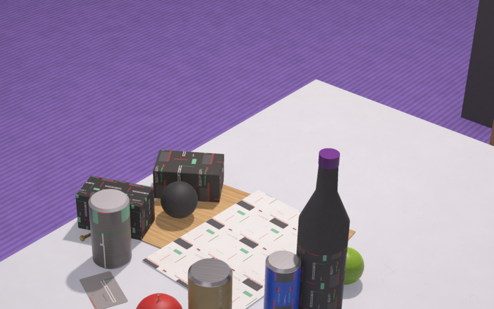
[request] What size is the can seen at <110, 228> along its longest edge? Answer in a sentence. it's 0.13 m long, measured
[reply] I'll go with the given 0.13 m.
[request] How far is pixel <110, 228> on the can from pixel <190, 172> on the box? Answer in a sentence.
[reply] I get 0.23 m.
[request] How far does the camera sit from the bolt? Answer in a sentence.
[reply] The depth is 1.62 m.
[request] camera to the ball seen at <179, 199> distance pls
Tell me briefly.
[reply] Depth: 1.64 m.
